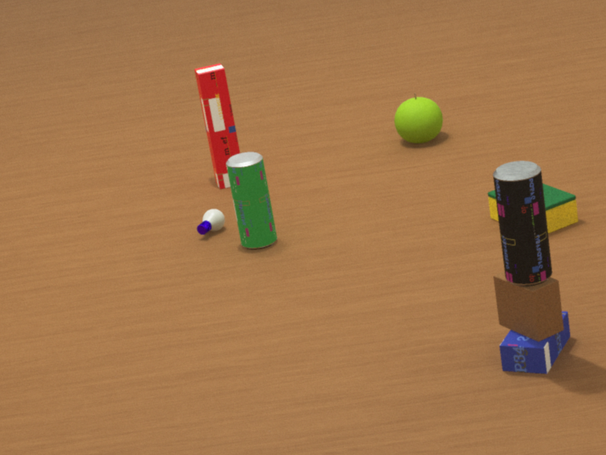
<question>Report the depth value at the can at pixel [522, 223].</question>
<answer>Maybe 5.6 ft.</answer>
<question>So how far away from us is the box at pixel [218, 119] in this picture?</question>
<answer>Somewhere near 8 ft.</answer>
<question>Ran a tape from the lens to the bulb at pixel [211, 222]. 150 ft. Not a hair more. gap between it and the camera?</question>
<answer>About 7.5 ft, going by the photo. Is 150 ft a typo?</answer>
